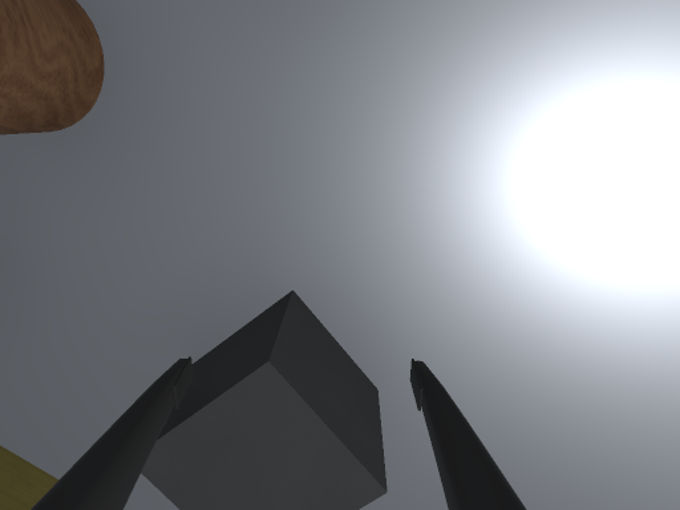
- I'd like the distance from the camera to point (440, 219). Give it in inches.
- Point (440, 219) sits 6.9 in from the camera.
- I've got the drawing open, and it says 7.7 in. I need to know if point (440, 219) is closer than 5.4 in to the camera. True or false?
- false
